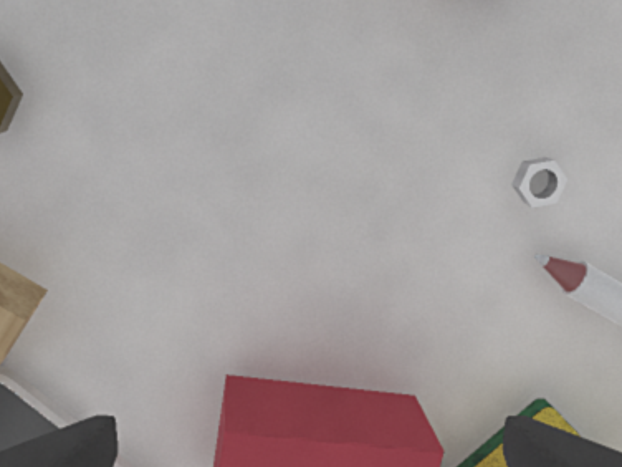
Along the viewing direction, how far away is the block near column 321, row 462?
19.8 cm
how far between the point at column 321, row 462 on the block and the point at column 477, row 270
7.8 cm
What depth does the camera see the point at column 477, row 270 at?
22.8 cm
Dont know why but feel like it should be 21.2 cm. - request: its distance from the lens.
22.8 cm
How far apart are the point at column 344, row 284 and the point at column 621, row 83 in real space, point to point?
10 cm
